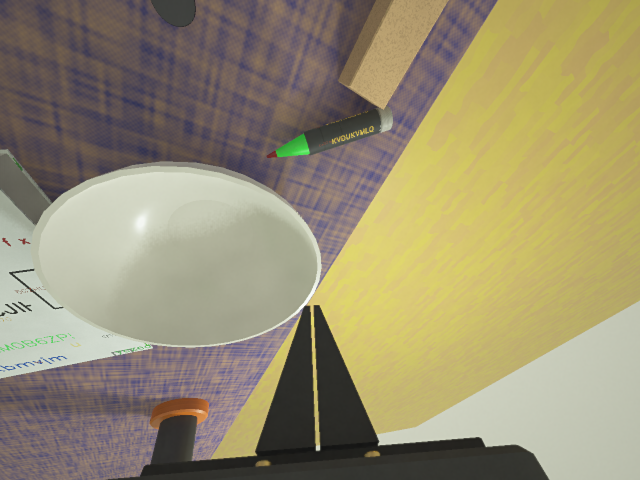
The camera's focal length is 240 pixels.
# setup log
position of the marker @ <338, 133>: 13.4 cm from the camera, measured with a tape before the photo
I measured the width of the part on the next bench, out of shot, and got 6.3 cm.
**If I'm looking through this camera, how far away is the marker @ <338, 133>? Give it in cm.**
13.4

